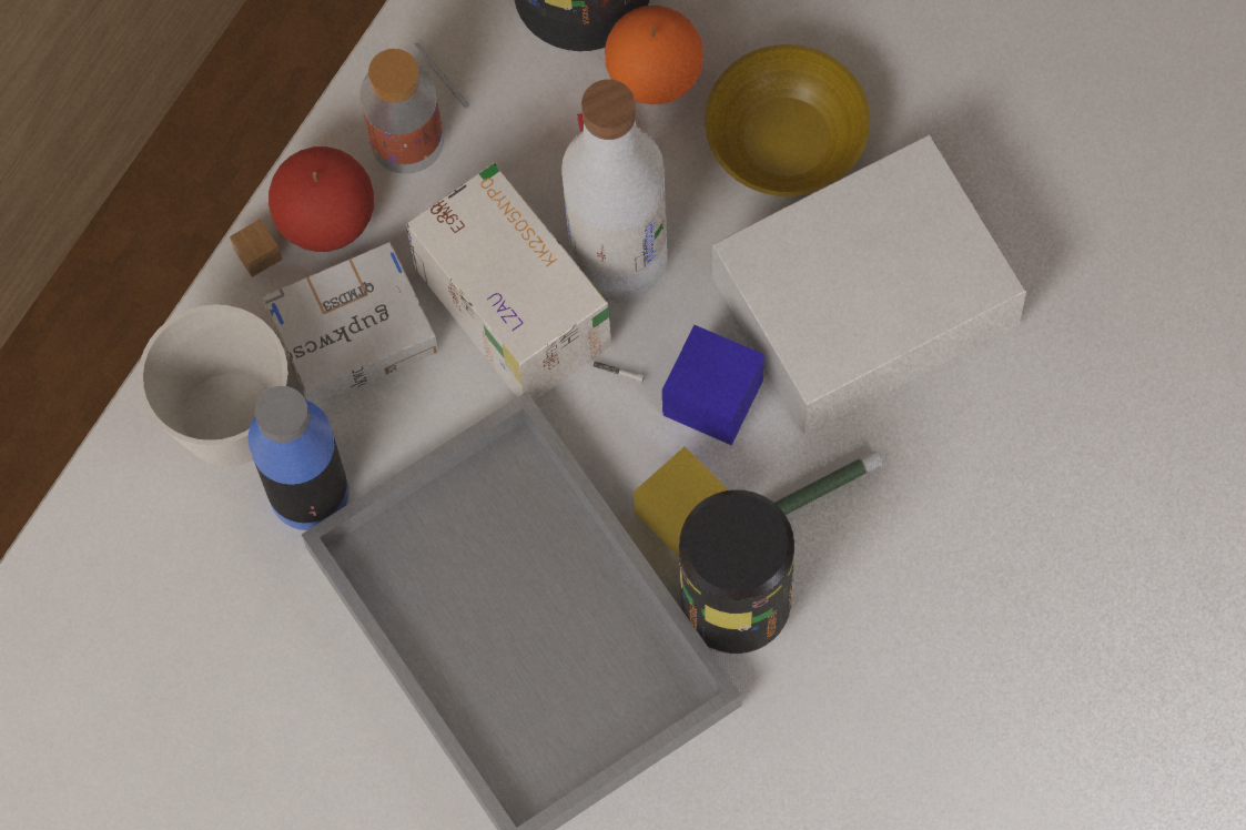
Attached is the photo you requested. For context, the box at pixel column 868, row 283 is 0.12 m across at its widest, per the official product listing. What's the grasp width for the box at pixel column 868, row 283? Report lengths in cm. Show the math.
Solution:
Actual size = 12.0 cm (from the question)
Answer: 12.0 cm
